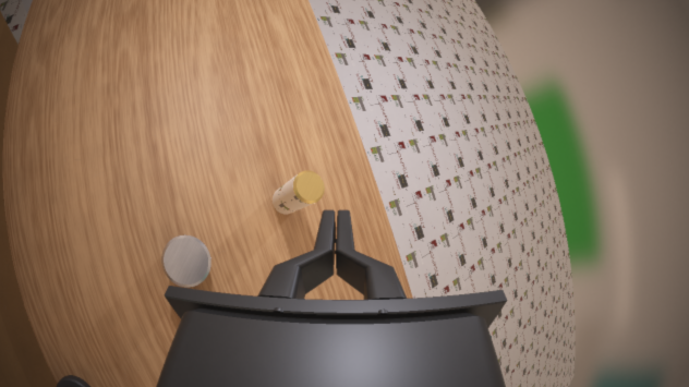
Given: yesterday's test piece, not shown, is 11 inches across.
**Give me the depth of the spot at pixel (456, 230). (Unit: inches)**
79.7

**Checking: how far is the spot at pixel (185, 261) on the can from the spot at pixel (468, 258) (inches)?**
83.7

